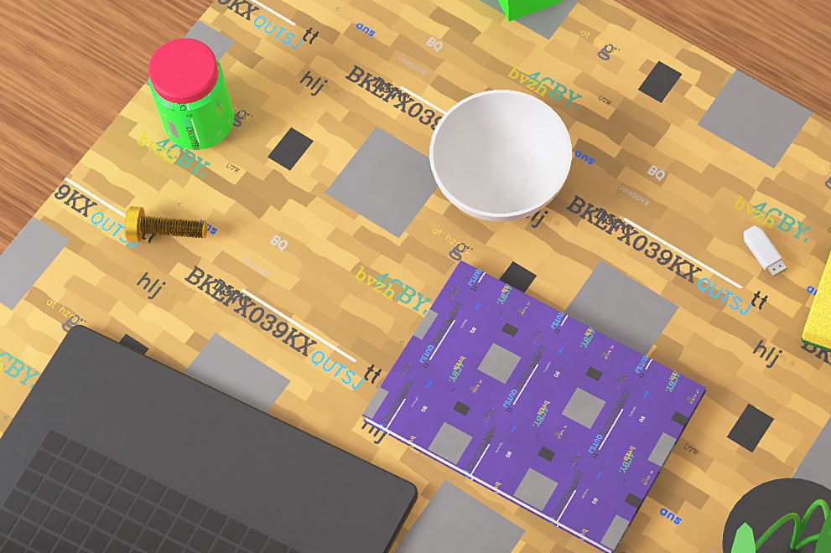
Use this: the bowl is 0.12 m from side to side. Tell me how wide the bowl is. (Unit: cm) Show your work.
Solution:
True span ≈ 12.0 cm (as stated)
No estimate is needed, so the answer is 12.0 cm.
